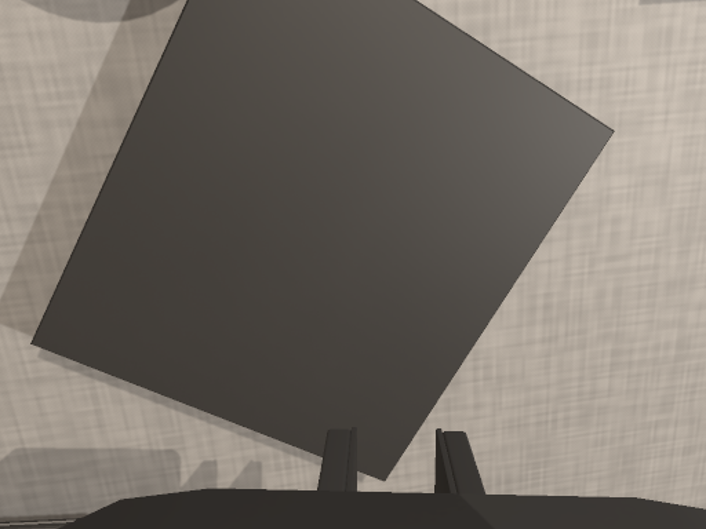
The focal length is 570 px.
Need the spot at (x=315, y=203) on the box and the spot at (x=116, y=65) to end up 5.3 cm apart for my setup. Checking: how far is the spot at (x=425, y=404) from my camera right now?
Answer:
24 cm
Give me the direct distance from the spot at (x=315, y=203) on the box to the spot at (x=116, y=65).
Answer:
8.6 cm
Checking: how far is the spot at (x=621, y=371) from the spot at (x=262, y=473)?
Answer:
17.7 cm
